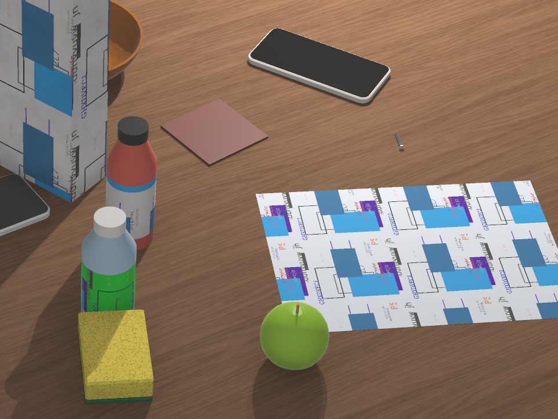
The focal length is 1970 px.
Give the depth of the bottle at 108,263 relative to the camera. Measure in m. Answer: 1.83
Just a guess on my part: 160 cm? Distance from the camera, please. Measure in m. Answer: 1.83
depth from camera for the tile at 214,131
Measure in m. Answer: 2.12
